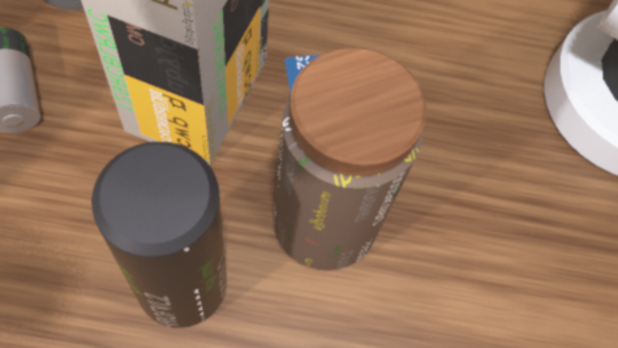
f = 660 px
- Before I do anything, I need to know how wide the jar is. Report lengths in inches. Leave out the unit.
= 2.3
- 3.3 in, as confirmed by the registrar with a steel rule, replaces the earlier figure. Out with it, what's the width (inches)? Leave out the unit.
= 3.3
